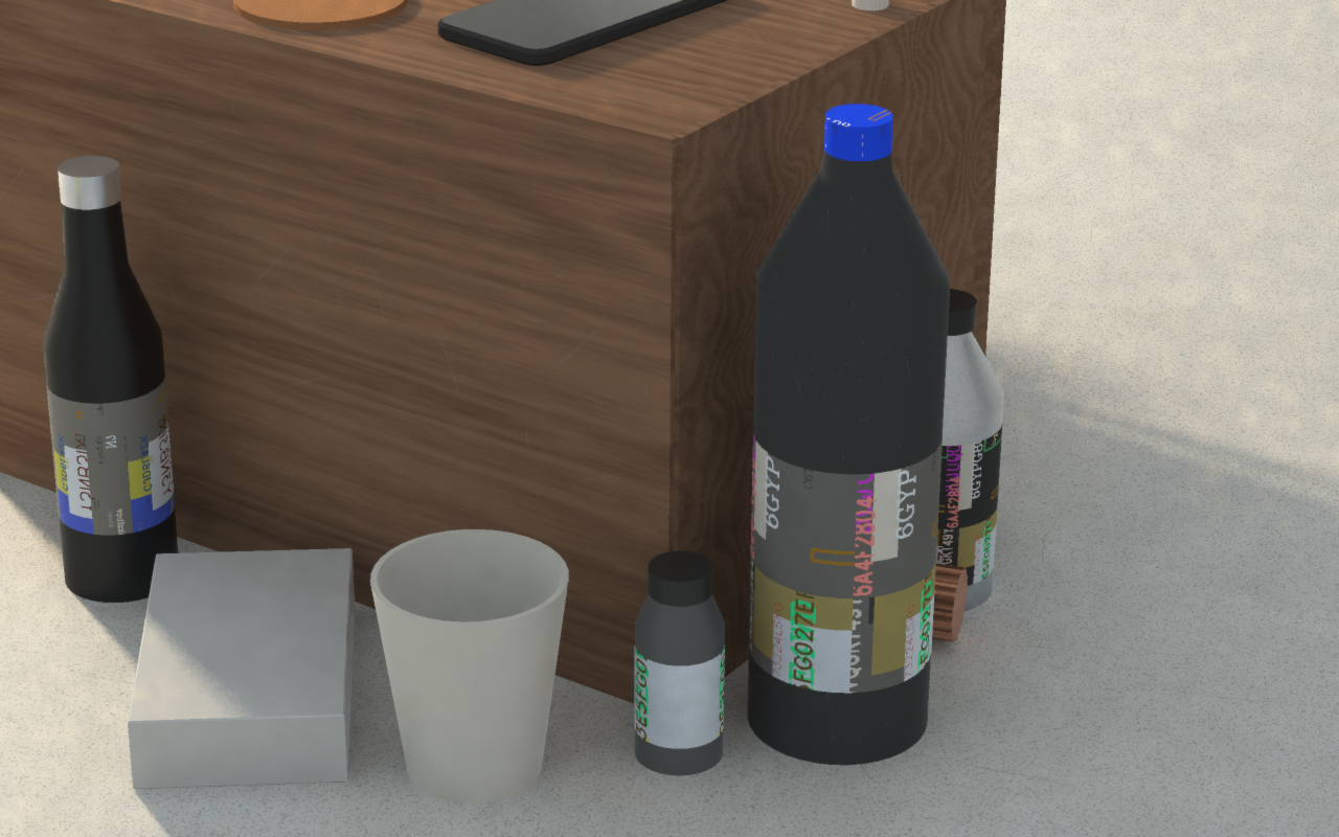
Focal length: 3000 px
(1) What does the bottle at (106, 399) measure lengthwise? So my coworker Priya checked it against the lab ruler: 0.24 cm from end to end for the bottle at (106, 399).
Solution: I think there's been a mix-up: it looks like 0.24 m, not 0.24 cm.
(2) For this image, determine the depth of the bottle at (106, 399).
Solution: 1.51 m
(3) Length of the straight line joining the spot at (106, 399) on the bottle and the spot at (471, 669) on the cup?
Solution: 0.28 m
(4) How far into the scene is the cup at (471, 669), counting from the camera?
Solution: 1.35 m
